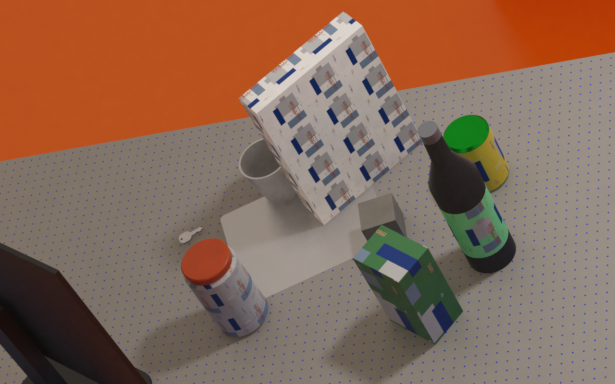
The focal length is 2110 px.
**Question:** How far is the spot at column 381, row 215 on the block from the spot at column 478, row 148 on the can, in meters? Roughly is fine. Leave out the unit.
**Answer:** 0.2

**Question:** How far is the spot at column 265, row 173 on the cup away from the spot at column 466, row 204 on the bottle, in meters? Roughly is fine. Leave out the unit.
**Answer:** 0.5

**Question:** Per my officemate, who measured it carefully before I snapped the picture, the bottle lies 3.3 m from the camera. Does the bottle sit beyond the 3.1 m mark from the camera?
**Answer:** Yep

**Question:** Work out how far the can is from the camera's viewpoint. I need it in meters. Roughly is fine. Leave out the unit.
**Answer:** 3.5

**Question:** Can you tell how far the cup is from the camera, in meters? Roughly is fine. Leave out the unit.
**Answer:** 3.7

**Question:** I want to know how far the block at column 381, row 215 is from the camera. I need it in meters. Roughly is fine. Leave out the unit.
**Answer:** 3.5

